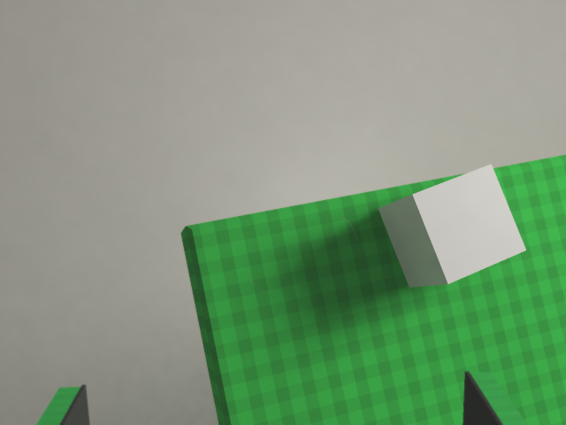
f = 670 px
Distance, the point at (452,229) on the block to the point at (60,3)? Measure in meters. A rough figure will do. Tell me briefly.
Roughly 0.97 m.
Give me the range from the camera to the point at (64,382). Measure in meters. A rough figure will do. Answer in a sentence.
That's 0.98 m.
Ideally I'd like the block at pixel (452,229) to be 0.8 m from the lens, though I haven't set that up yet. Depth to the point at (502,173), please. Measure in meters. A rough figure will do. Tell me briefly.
Roughly 0.3 m.
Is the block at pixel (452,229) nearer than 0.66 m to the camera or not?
Yes.
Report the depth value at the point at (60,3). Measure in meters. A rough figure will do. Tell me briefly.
Estimated at 1.06 m.
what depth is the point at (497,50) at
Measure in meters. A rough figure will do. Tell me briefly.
Somewhere near 1.23 m.
